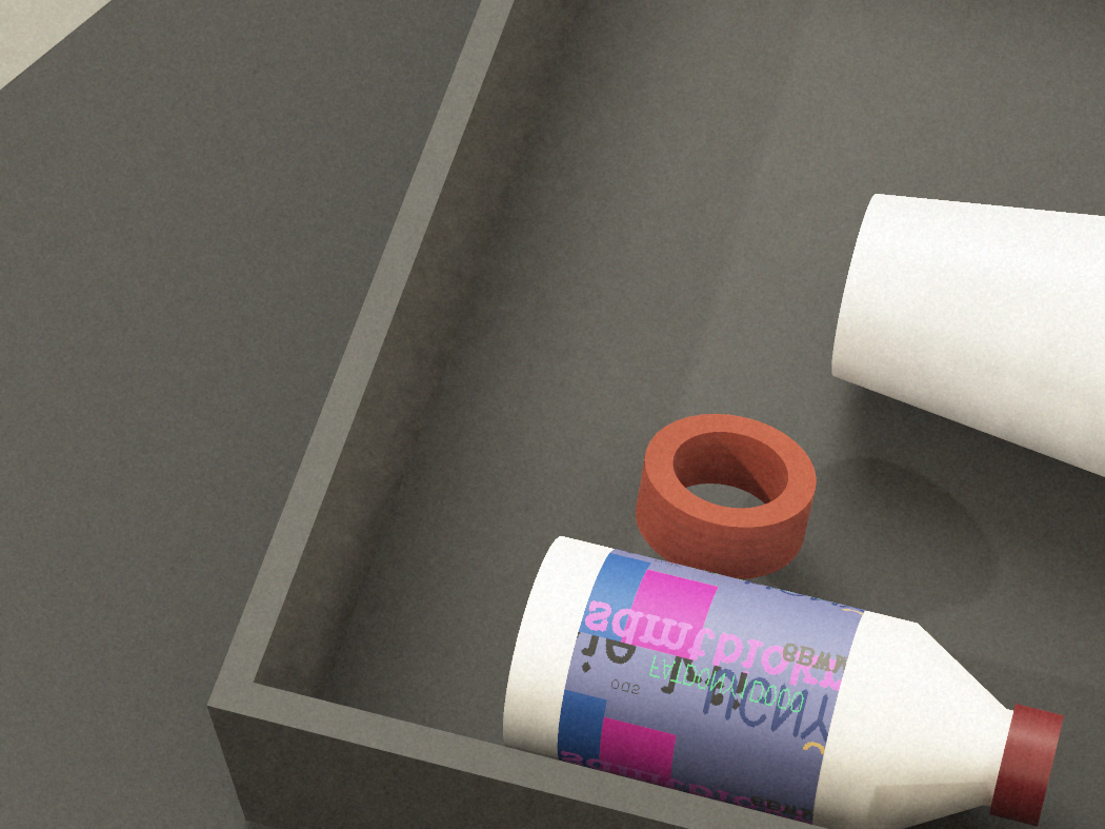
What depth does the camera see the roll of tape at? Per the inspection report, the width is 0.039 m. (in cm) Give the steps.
Physical size ≈ 3.9 cm (as stated)
Edge pixels: (642, 475), (810, 513)
Apparent size = √((810 - 642)² + (513 - 475)²) = 172 px
Focal length ≈ 3050 px
Depth = focal length × physical size / apparent size = 3050 × 3.9 / 172 = 69.2 cm
